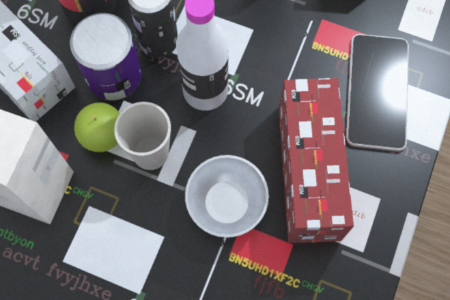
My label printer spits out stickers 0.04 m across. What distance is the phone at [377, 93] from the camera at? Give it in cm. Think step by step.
Physical size ≈ 7.6 cm
Edge pixels: (348, 91), (407, 94)
Size in the image = √((407 - 348)² + (94 - 91)²) = 59 px
Focal length ≈ 710 px
Distance = focal length × physical size / size in the image = 710 × 7.6 / 59 = 91.5 cm
